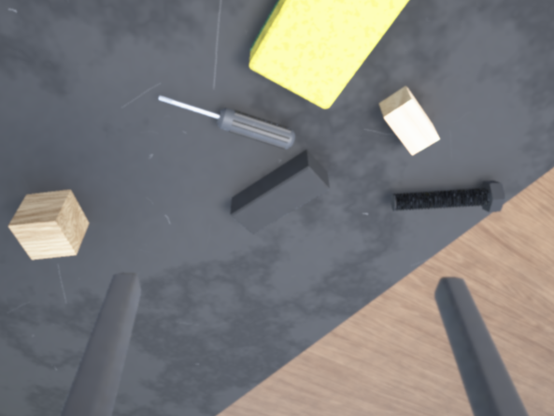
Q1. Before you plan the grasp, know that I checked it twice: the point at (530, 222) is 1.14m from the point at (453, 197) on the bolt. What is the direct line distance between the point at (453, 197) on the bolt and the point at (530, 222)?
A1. The point at (453, 197) on the bolt and the point at (530, 222) are 1.14m apart.

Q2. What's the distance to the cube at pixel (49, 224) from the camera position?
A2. The cube at pixel (49, 224) has a depth from the camera of 0.36m.

